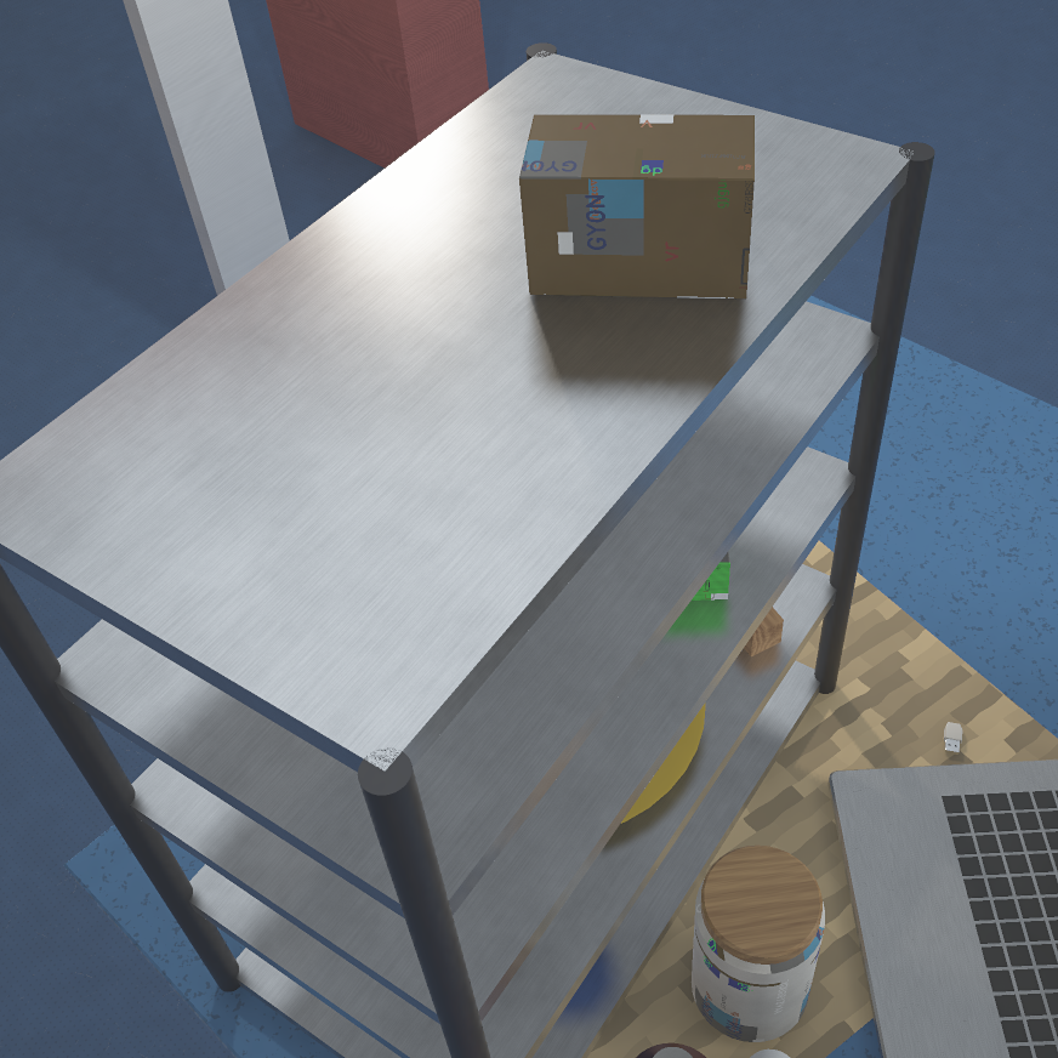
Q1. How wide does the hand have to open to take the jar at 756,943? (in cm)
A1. 8.4 centimeters

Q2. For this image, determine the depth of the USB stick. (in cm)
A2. 109.5 centimeters

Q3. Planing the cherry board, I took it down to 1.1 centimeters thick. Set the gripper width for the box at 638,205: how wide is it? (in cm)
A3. 11.5 centimeters

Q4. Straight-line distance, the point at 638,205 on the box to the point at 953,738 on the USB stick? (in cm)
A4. 65.7 centimeters

